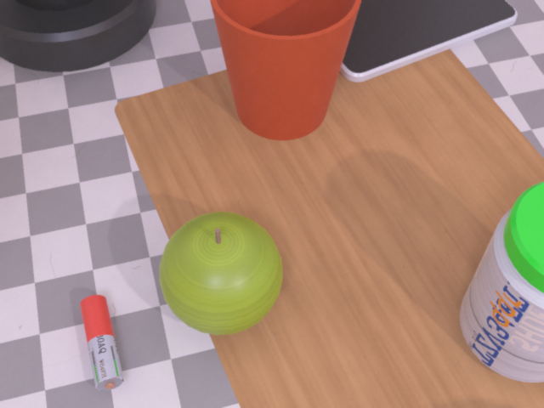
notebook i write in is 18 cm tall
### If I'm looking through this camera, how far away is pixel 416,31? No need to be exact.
Roughly 53 cm

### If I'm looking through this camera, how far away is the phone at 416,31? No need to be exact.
Roughly 53 cm

